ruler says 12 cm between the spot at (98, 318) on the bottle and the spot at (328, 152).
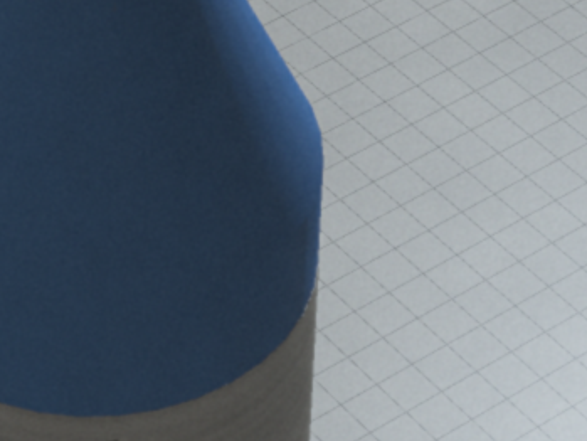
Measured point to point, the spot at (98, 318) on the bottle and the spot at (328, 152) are 12 cm apart.
